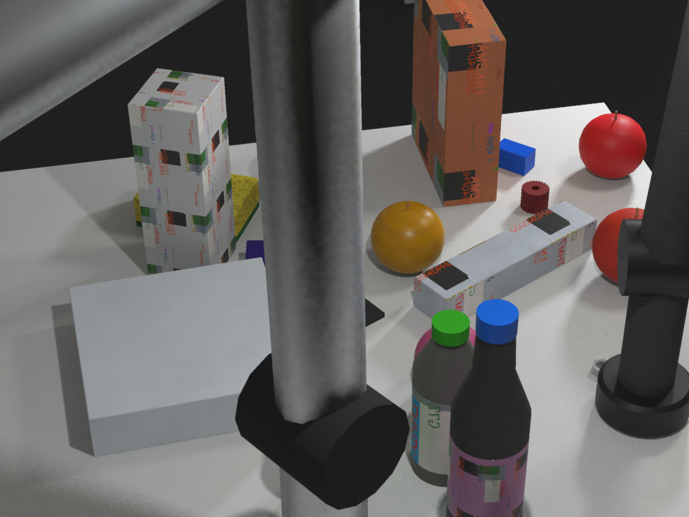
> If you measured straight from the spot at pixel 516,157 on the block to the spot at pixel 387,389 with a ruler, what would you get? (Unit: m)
0.385 meters.
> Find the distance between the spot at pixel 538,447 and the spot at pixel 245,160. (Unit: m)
0.54 meters.
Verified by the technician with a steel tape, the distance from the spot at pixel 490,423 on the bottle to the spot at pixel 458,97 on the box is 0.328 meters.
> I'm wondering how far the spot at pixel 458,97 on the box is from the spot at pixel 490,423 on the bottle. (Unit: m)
0.328 meters.
